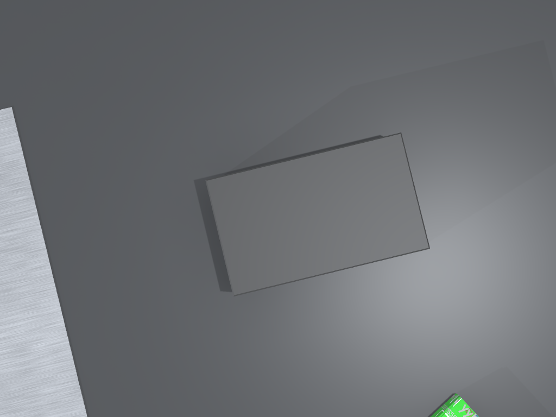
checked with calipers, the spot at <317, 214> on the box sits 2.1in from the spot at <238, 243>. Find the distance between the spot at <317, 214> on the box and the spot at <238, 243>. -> 2.1in
